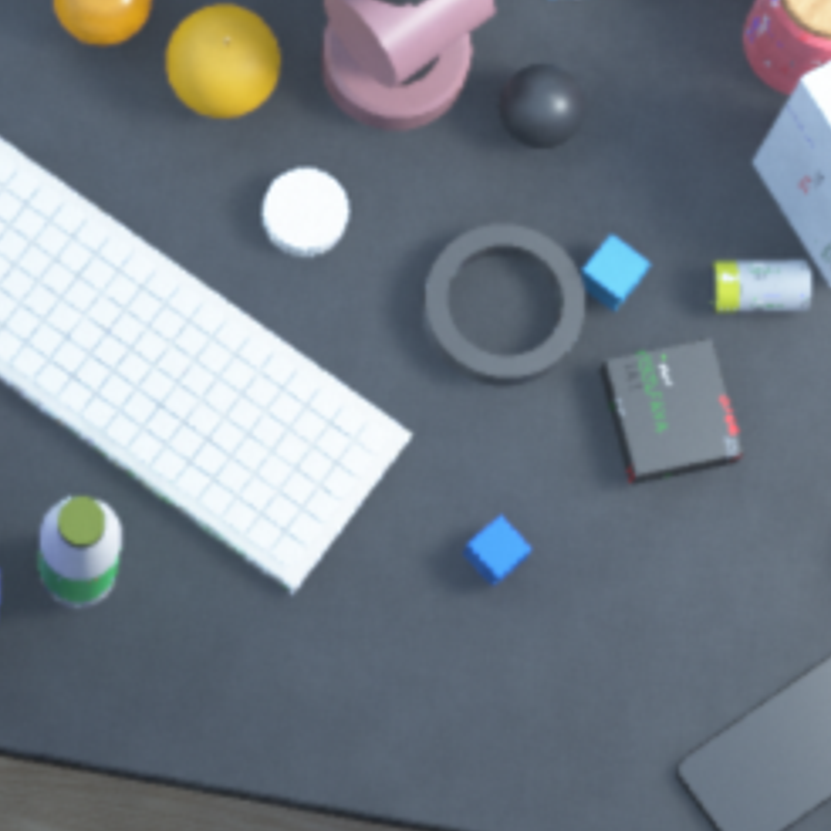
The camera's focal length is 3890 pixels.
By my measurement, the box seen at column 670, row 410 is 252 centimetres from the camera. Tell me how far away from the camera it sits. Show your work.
Depth = 252.0 cm (as stated)
Answer: 252.0 cm
